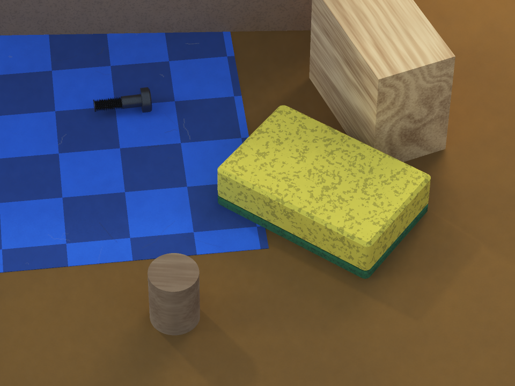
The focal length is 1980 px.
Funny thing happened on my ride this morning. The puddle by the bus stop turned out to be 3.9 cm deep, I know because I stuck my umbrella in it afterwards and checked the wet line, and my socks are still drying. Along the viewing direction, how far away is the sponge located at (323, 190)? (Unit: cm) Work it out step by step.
Real size ≈ 7.3 cm
Edges: (295, 243), (350, 136)
Size in pixels = √((350 − 295)² + (243 − 136)²) = 120 px
Distance from the camera = focal length × real size / size in pixels = 1980 × 7.3 / 120 = 120.5 cm
